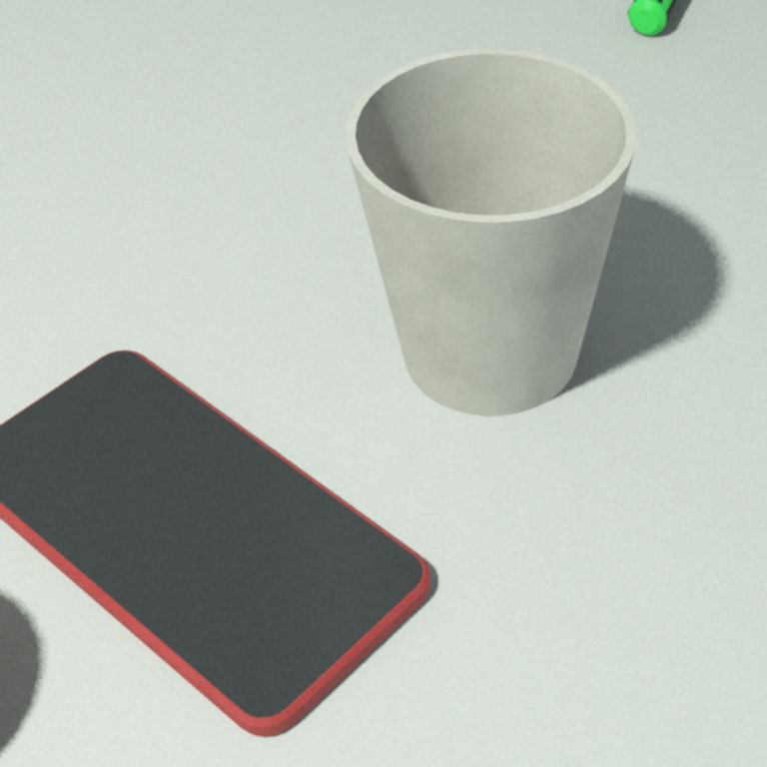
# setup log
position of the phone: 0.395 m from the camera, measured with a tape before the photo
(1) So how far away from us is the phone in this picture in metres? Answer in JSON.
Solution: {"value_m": 0.395}
